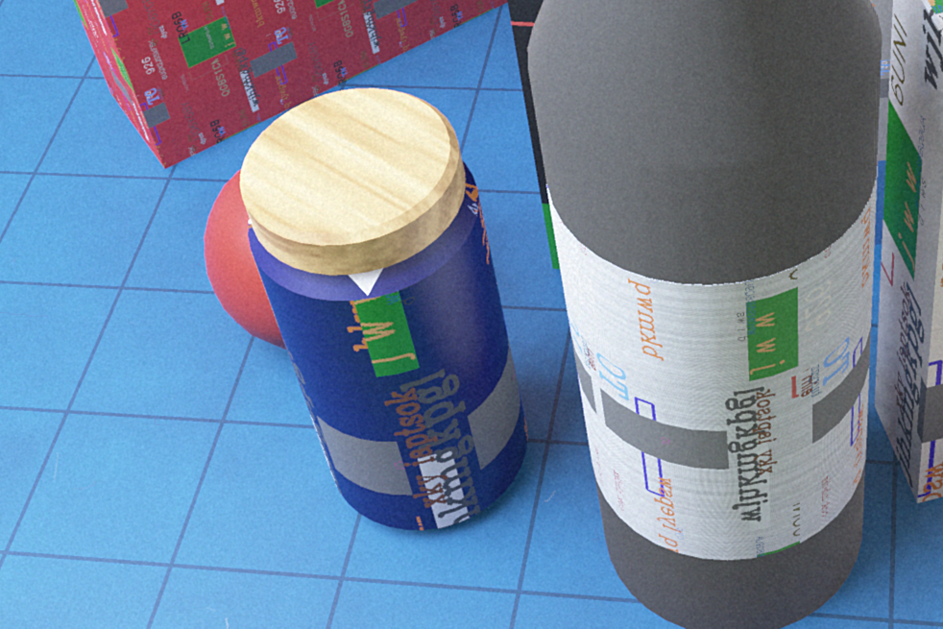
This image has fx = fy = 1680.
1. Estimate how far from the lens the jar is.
Approx. 422 millimeters
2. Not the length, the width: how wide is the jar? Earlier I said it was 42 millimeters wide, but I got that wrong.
Approx. 59 millimeters
